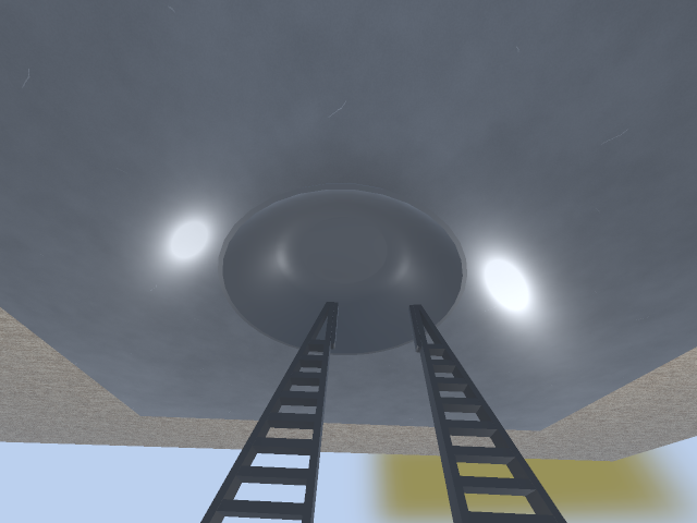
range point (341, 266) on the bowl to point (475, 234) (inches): 5
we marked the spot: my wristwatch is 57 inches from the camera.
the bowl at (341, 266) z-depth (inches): 9
